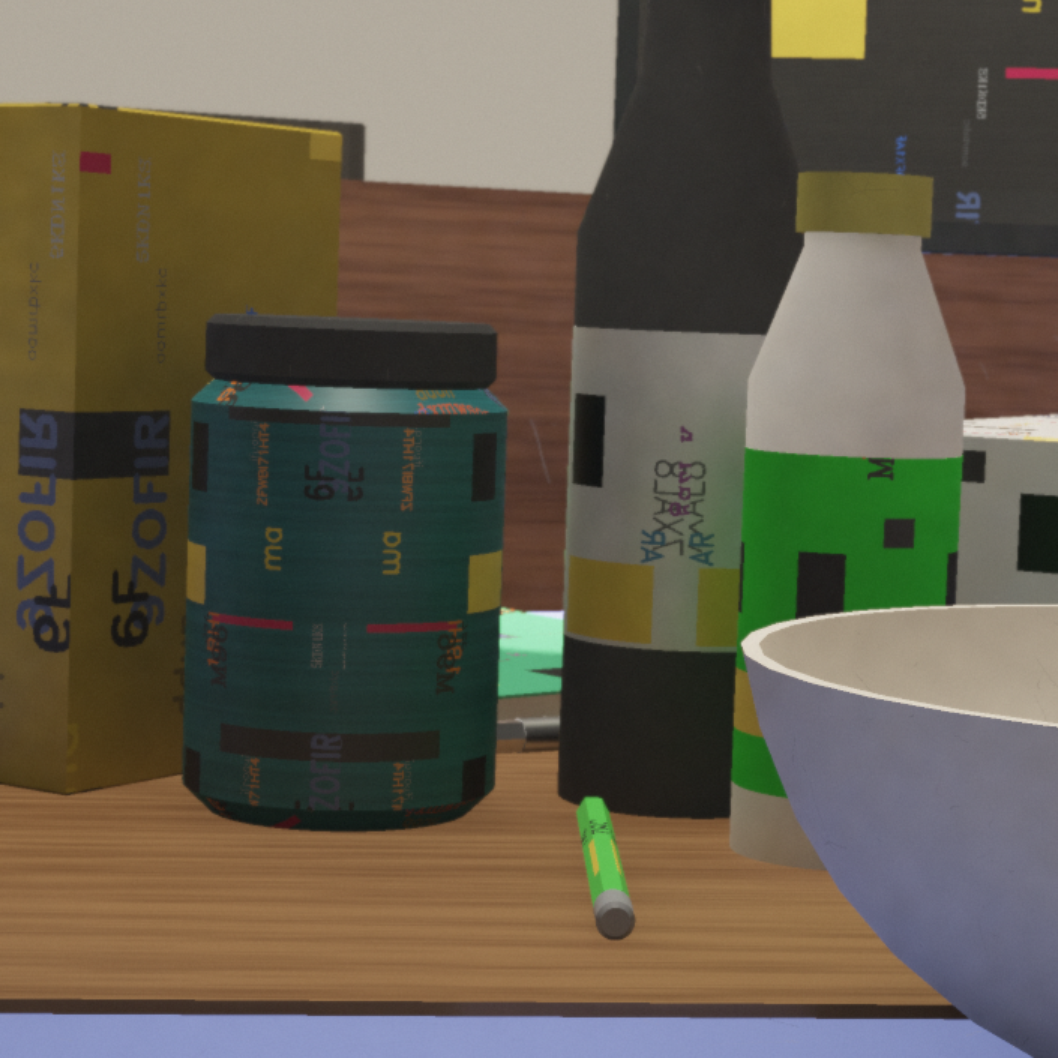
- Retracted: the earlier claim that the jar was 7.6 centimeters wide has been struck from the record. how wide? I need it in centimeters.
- approximately 7.1 centimeters
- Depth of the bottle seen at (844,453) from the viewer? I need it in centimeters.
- approximately 59.3 centimeters
